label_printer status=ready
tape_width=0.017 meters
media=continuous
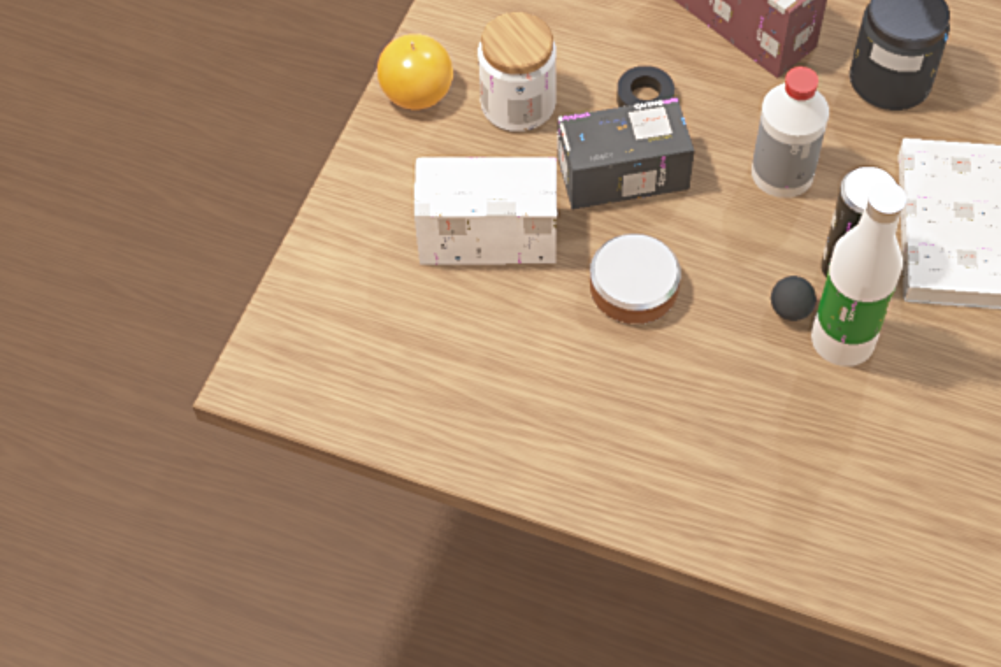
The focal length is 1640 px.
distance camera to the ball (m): 1.51
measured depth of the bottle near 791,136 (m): 1.54
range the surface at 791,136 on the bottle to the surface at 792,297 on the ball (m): 0.15
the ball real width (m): 0.04
